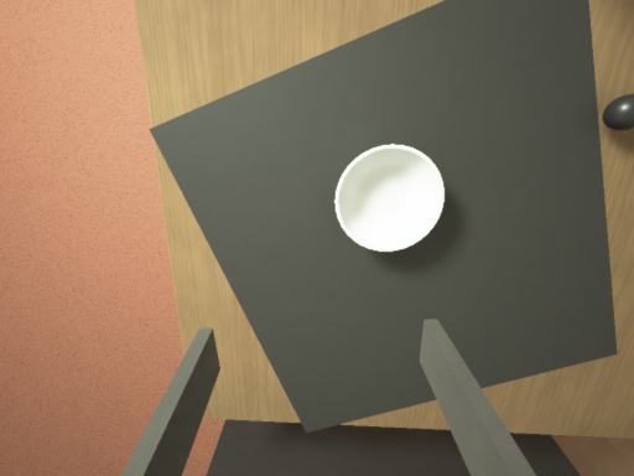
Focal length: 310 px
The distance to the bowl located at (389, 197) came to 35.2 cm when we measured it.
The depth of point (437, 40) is 30.4 cm.
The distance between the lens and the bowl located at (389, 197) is 35.2 cm.
